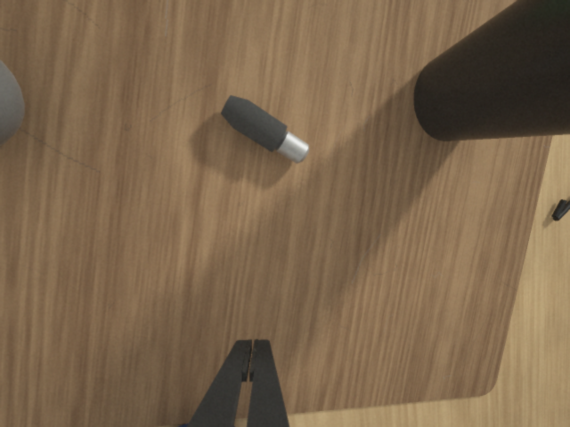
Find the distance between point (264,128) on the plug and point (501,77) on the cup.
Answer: 89 millimeters
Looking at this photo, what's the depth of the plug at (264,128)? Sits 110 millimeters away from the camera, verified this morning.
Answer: 110 millimeters
